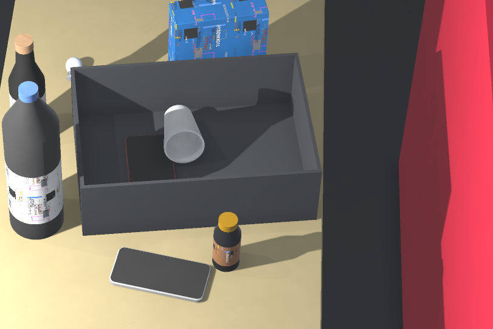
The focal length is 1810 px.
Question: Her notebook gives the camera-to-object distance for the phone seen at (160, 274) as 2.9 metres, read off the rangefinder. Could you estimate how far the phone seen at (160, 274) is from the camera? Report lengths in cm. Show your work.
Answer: Depth = 290.0 cm, as given
No estimate is needed, so the answer is 290.0 cm.
